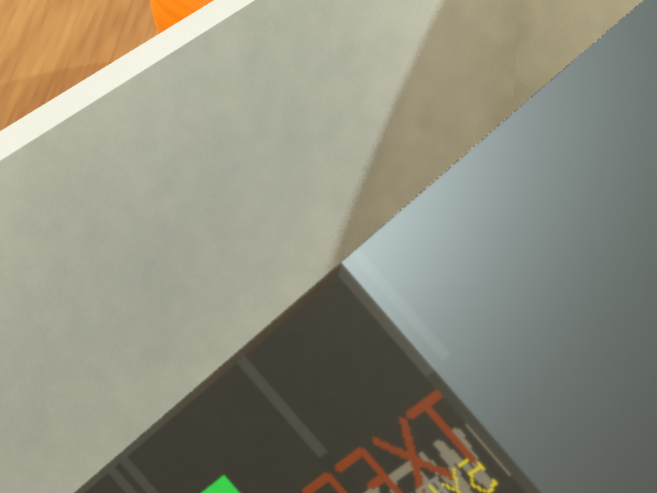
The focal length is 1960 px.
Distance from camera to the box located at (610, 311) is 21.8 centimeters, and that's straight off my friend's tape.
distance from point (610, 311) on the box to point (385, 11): 17 centimeters
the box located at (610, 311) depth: 21.8 centimeters
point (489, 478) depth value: 20 centimeters
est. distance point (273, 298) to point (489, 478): 17.5 centimeters
